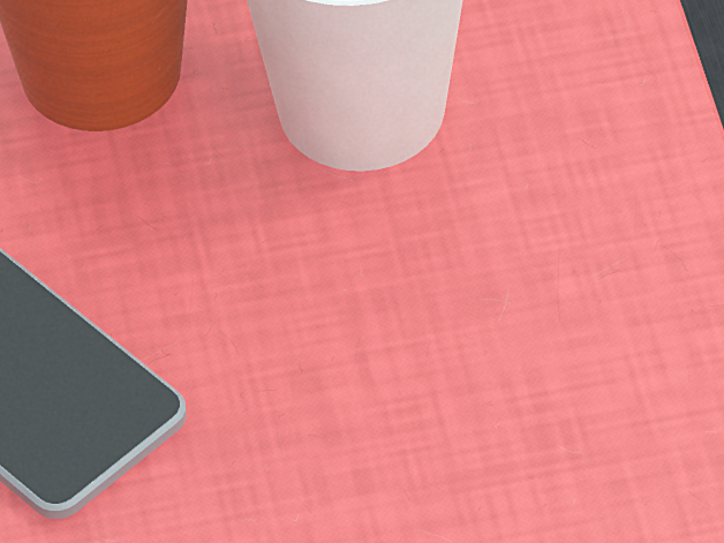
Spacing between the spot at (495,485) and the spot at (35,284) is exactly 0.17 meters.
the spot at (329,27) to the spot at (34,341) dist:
0.14 meters.
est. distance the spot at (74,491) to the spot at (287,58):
0.16 meters.
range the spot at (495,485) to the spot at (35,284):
0.17 meters.
